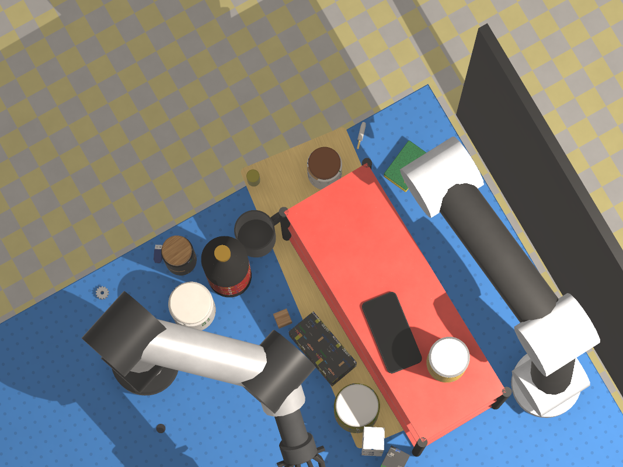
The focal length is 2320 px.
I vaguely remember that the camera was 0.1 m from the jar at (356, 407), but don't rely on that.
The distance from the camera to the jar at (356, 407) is 4.4 m.
